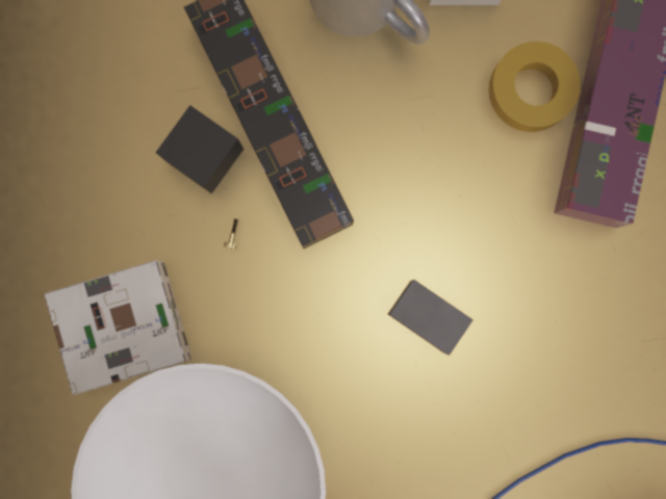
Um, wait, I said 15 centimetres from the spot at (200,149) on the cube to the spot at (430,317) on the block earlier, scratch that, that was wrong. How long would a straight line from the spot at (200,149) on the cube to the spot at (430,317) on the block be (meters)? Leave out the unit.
0.199
